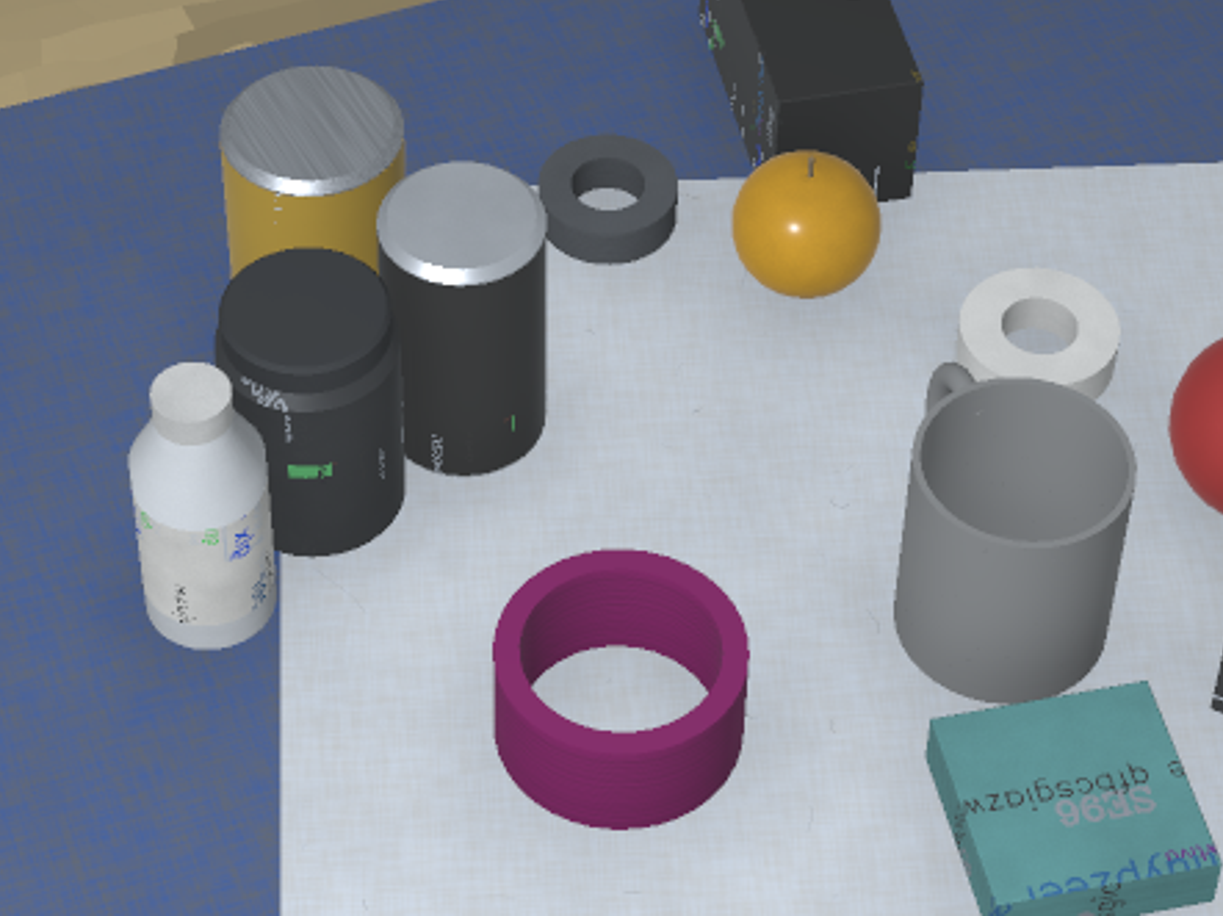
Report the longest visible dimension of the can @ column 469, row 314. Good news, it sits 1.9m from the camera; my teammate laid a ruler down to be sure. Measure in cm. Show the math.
Depth = 190.0 cm (from the question)
Endpoints: (462, 161), (462, 474)
Size in the image = 474 - 161 = 313 px
Focal length ≈ 3660 px
True size = depth · size in the image / focal length = 190.0 · 313 / 3660 = 16.2 cm
